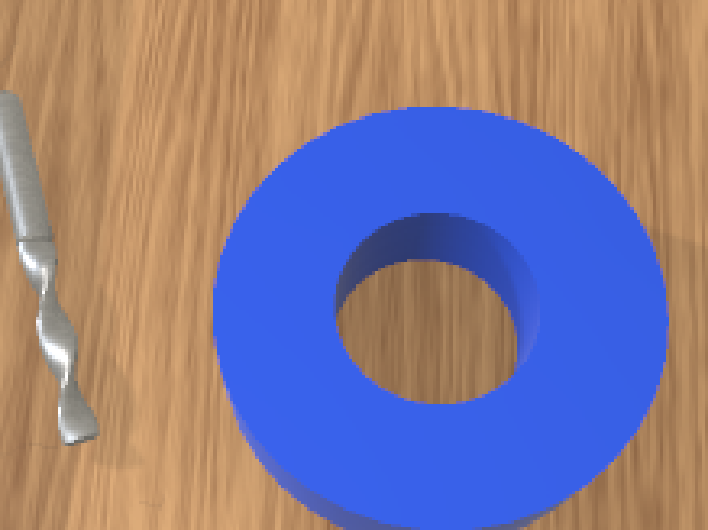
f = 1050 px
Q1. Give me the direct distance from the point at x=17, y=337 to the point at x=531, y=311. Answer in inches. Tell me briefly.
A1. Approximately 3.5 inches.

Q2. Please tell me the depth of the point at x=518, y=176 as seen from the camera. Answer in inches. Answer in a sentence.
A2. It's 6.9 inches away.

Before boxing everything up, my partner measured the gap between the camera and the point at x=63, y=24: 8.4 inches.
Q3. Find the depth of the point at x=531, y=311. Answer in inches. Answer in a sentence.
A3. The depth is 7 inches.

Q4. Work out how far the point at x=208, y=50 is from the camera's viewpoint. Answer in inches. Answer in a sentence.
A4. That's 8.3 inches.

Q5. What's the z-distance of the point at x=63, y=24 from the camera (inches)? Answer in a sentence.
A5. It's 8.4 inches.

